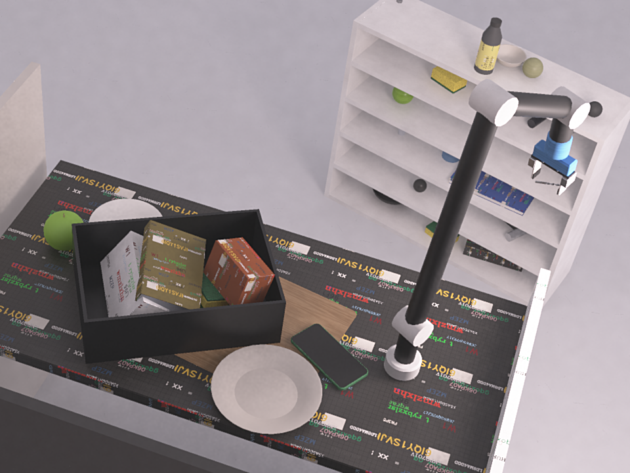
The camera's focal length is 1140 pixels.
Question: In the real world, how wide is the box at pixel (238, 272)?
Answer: 0.1 meters

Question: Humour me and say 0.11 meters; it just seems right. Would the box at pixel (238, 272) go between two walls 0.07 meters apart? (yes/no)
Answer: no

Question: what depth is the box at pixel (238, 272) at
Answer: 2.19 meters

